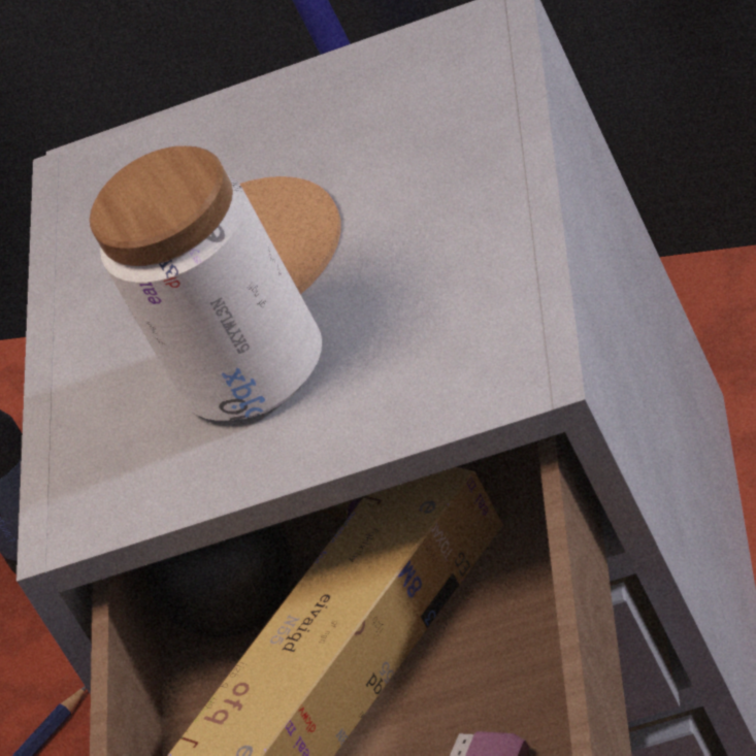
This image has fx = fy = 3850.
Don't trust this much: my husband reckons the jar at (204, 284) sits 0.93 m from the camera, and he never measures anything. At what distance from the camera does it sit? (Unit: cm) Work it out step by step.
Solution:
True size ≈ 12.7 cm
Opposite edges: (136, 160), (273, 408)
Size in pixels = √((273 - 136)² + (408 - 160)²) = 283 px
Distance = focal length × true size / size in pixels = 3850 × 12.7 / 283 = 172.8 cm
